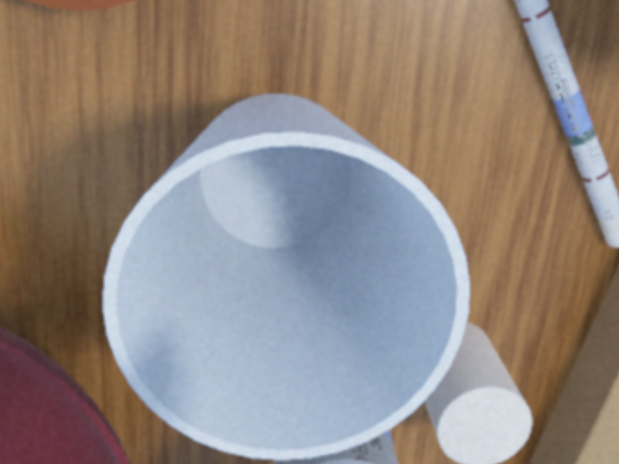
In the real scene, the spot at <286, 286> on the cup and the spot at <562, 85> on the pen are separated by 12 centimeters, point to point.
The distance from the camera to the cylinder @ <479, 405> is 27 centimeters.
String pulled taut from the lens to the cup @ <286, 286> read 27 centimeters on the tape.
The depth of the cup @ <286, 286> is 27 centimeters.
